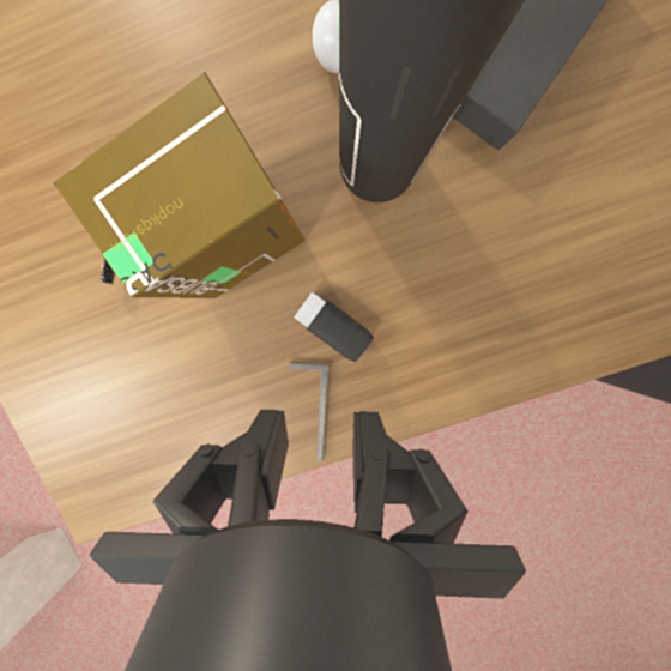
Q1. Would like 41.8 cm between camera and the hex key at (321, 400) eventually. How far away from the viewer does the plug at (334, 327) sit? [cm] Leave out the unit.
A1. 18

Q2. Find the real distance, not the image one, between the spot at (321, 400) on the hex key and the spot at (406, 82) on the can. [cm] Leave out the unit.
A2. 17.6

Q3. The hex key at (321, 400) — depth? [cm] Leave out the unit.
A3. 20

